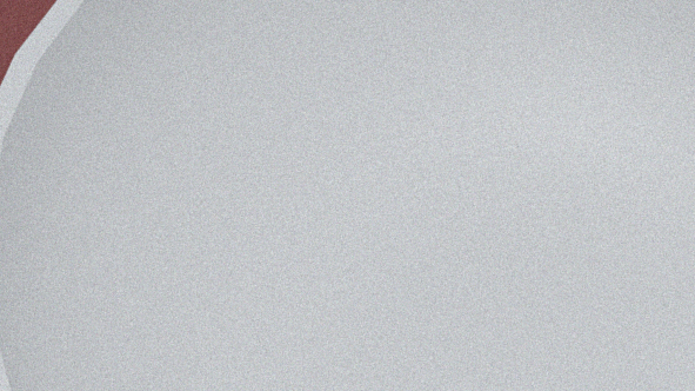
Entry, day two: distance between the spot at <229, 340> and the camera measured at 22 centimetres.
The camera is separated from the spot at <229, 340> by 22 centimetres.
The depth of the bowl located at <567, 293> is 23.9 centimetres.
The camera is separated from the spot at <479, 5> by 25.4 centimetres.
